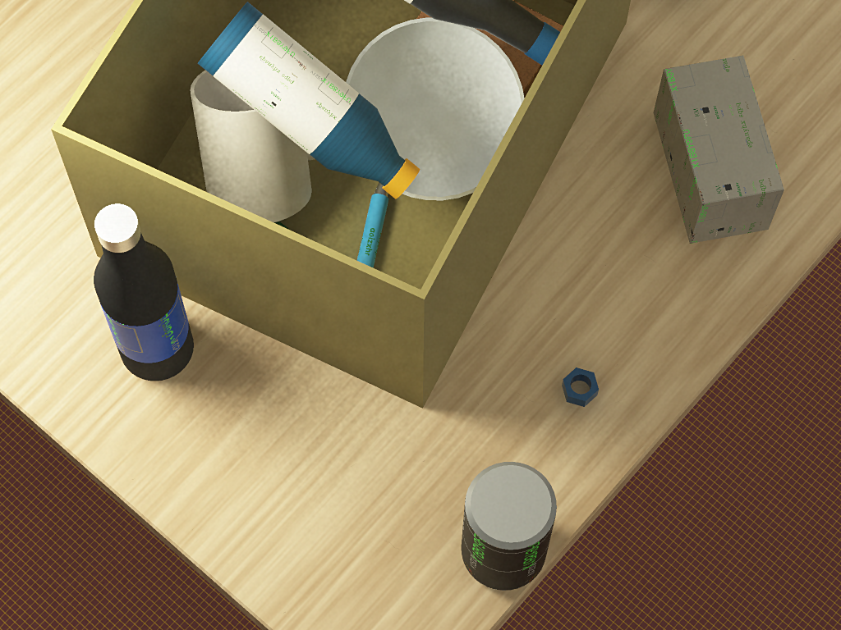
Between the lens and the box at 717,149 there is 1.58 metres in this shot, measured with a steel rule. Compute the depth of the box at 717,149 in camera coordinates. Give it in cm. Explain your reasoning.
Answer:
Depth ≈ 158.0 cm (as stated)
There's nothing to calculate: the depth is 158.0 cm.
